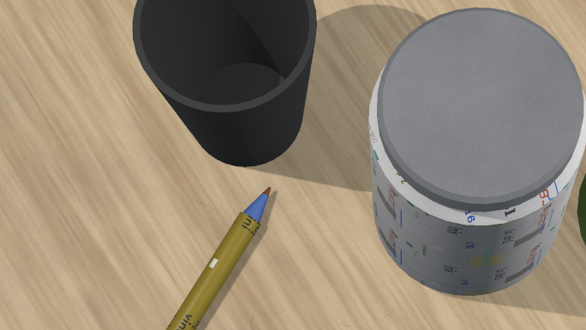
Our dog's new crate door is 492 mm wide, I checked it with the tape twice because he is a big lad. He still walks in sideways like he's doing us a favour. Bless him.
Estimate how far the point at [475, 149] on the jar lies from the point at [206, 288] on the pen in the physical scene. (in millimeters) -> 175 mm
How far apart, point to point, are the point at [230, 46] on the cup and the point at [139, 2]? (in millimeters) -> 93 mm
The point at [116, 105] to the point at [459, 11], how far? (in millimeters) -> 208 mm
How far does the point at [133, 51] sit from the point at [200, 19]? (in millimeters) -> 67 mm
